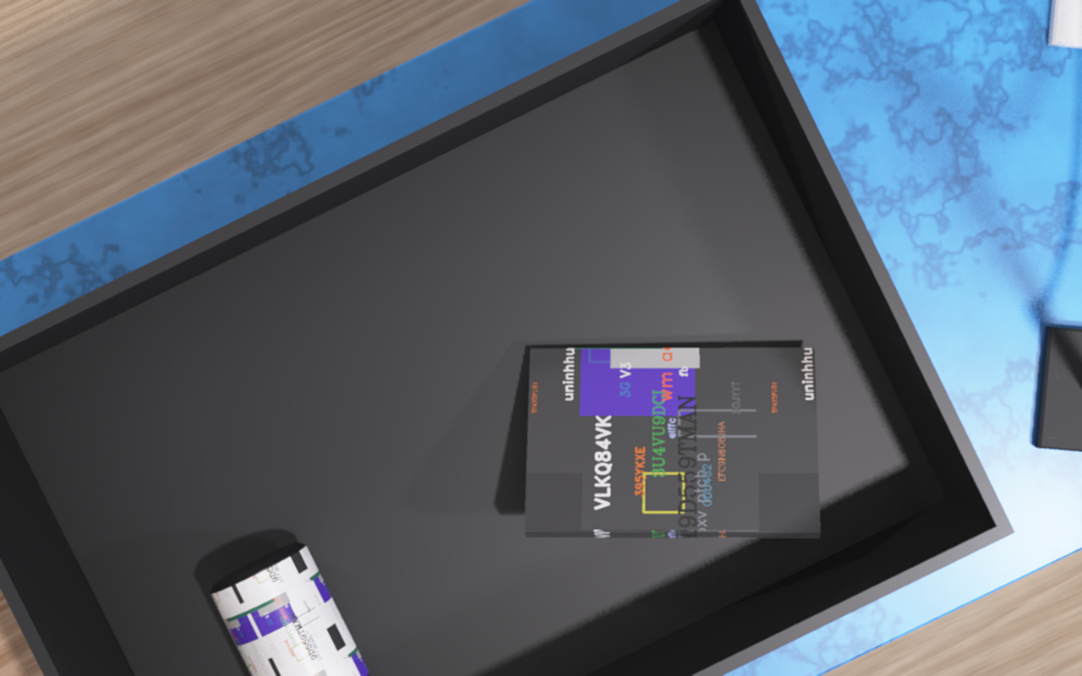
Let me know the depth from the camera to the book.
1.45 metres

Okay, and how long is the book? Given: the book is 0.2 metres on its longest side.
0.2 metres

